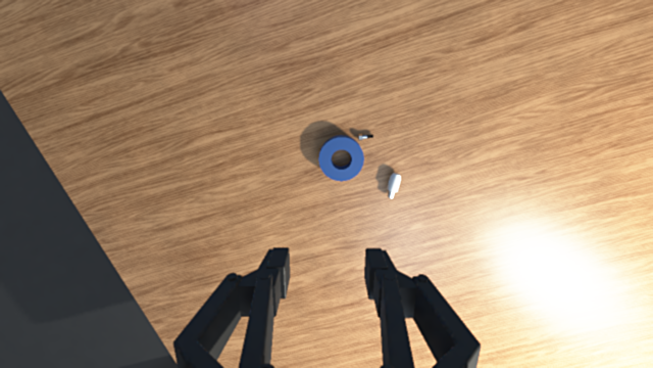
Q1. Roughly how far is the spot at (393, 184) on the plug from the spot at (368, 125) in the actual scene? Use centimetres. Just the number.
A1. 10.1

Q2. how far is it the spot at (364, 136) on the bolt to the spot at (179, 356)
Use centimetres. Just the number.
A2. 38.8

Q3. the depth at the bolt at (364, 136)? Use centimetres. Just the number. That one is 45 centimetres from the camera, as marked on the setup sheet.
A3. 45

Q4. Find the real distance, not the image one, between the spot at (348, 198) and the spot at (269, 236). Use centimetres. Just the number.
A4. 15.5

